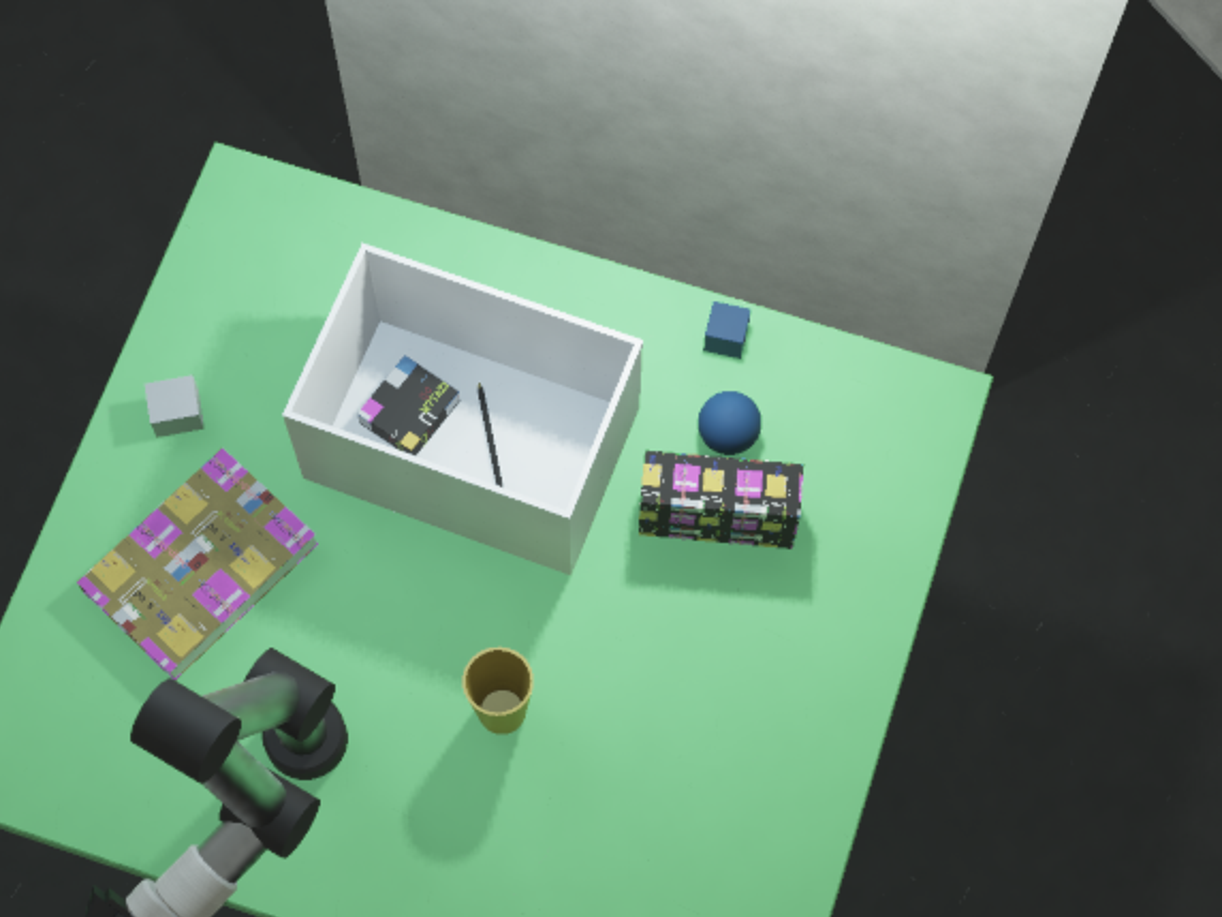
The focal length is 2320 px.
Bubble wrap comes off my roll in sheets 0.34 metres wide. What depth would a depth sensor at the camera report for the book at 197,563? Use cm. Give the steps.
Real span ≈ 20.1 cm
Edges: (126, 631), (270, 494)
Span in the image = sqrt((270 - 126)^2 + (631 - 494)^2) = 199 px
Depth = focal length * real span / span in the image = 2320 * 20.1 / 199 = 234.3 cm
